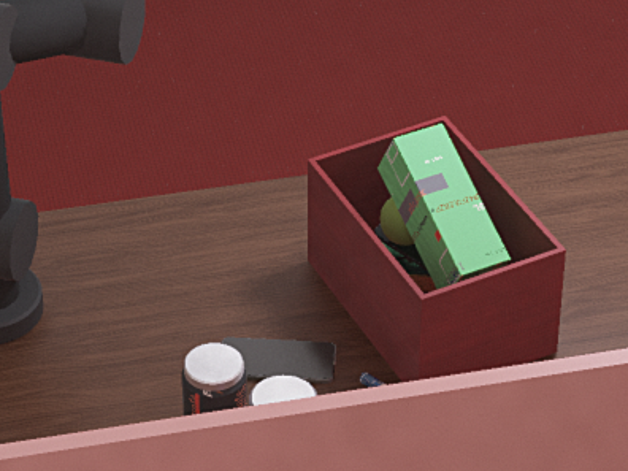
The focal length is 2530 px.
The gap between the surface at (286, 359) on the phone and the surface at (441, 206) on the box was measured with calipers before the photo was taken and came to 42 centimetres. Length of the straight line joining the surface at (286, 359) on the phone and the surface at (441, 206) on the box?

42 centimetres

